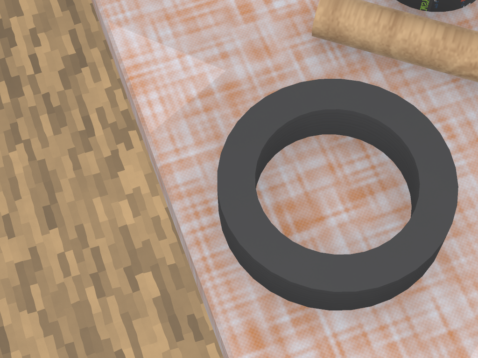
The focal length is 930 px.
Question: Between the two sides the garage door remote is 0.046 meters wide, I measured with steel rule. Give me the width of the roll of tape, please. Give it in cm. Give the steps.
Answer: Depth ~ 42.7 cm
Edges: (217, 194), (457, 194)
Size in pixels = 457 - 217 = 240 px
Real size = depth * size in pixels / focal length = 42.7 * 240 / 930 = 11.0 cm
